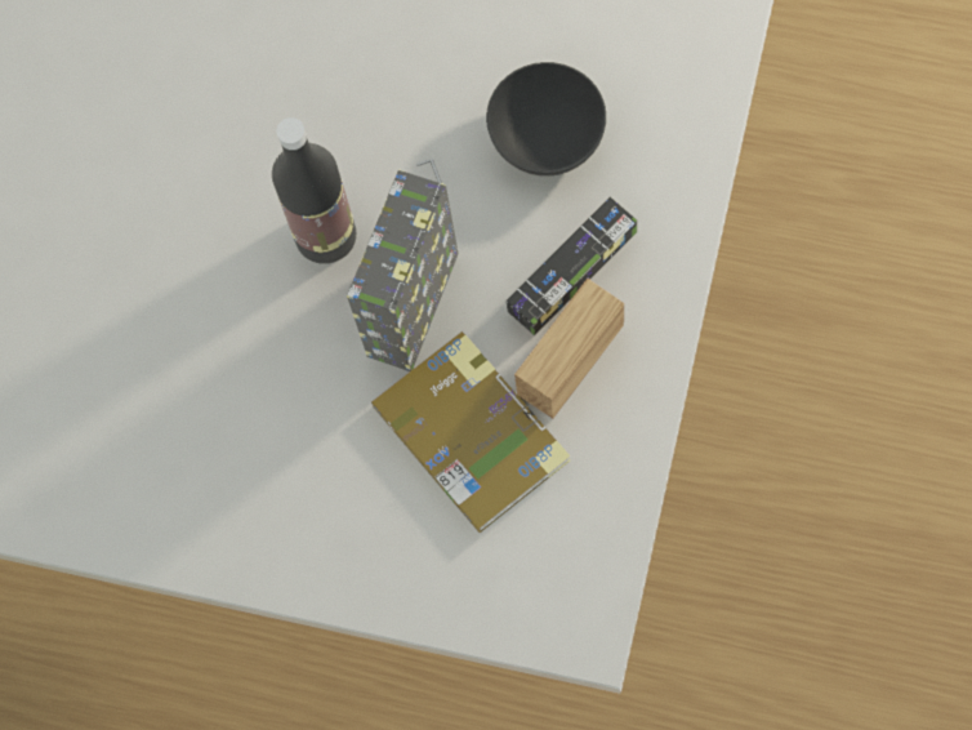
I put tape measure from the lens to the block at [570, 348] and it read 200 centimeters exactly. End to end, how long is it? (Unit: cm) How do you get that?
Distance from the camera ≈ 200.0 cm (as stated)
Edges: (529, 402), (611, 294)
Span in pixels = √((611 − 529)² + (402 − 294)²) = 136 px
Focal length ≈ 2170 px
True span = distance from the camera × span in pixels ÷ focal length = 200.0 × 136 ÷ 2170 = 12.5 cm
